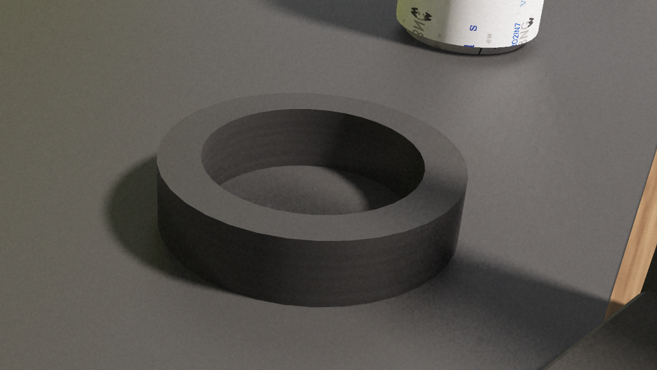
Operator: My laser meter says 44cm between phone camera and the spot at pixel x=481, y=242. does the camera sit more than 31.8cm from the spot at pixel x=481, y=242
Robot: yes
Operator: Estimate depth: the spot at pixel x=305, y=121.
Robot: 48cm
